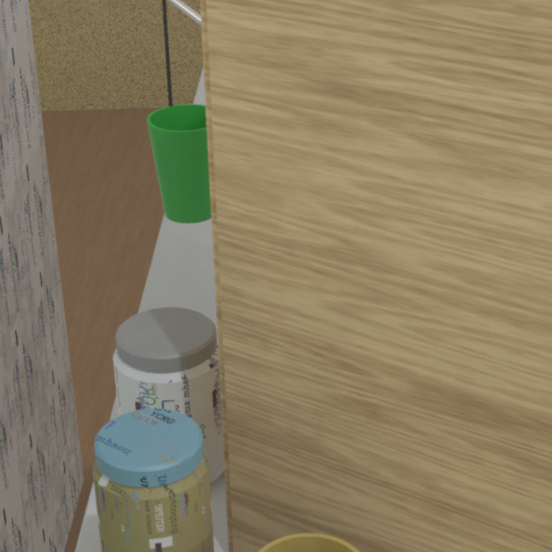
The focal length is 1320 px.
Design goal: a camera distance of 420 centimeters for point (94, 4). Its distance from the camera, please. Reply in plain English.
I'd say 373.2 centimeters.

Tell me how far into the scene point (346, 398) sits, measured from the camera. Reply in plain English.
Maybe 78.7 centimeters.

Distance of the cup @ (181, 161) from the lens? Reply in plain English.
About 116.5 centimeters.

